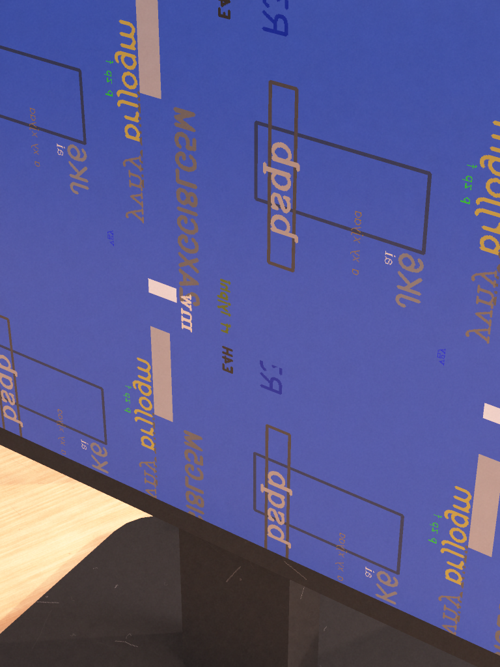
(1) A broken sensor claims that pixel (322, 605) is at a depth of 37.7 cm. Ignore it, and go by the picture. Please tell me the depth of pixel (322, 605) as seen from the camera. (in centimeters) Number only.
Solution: 67.8
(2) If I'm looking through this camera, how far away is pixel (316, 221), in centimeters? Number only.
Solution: 46.6
